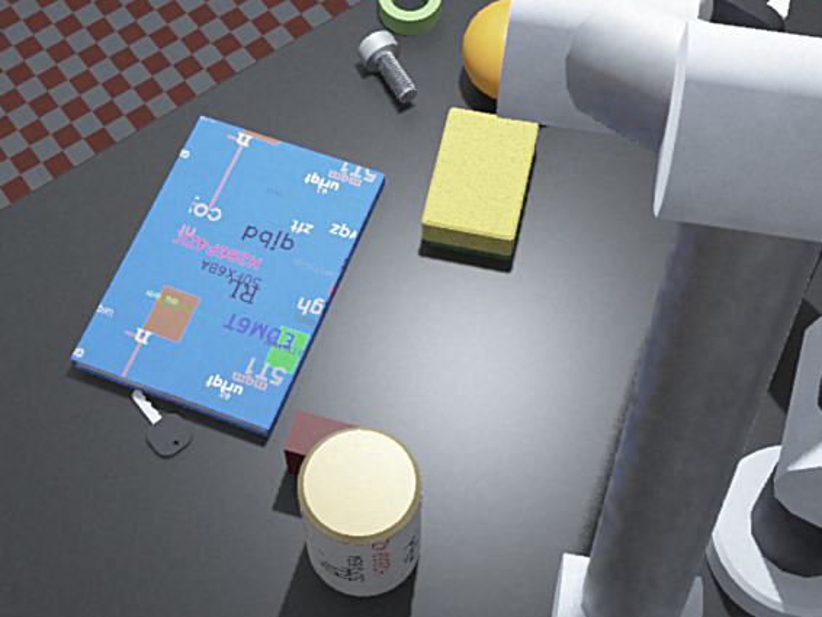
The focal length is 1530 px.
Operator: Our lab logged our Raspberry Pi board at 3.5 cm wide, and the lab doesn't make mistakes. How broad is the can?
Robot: Looks like 7 cm.
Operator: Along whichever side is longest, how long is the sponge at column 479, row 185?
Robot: It's about 10.7 cm long.
